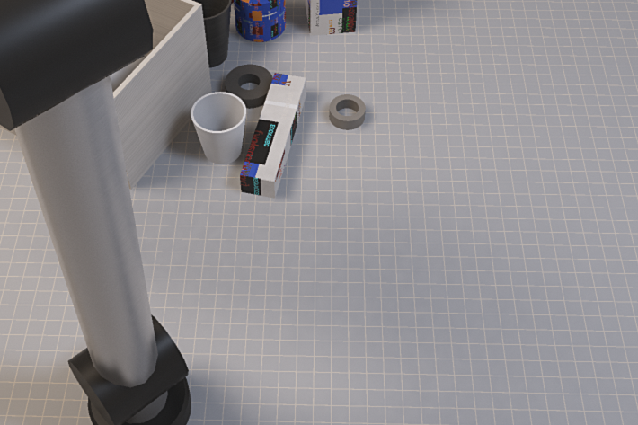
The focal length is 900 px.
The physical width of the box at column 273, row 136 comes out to 5 cm.
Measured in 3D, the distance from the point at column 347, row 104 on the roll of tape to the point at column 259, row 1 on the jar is 20 cm.
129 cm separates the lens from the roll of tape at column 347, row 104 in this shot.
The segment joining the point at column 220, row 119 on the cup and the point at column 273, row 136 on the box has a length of 8 cm.
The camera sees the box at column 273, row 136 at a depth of 122 cm.
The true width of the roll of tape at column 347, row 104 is 5 cm.
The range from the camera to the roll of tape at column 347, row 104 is 129 cm.
